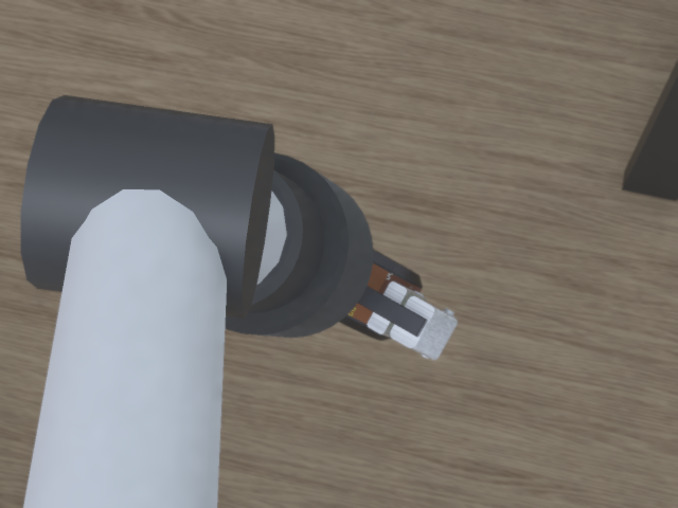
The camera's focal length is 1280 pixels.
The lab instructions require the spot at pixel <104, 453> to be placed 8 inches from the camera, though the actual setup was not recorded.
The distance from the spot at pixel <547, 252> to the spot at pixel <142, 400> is 60.8 inches.
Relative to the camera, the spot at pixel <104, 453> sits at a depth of 10.7 inches.
